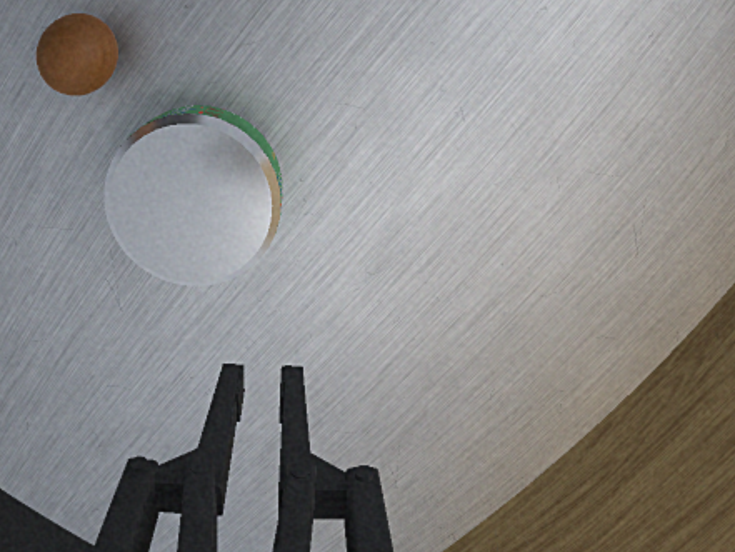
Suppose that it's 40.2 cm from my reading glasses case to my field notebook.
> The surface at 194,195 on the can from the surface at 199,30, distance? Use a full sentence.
The 3D distance between the surface at 194,195 on the can and the surface at 199,30 comes to 8.2 cm.
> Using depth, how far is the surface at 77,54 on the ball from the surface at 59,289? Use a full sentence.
The segment joining the surface at 77,54 on the ball and the surface at 59,289 has a length of 14.4 cm.
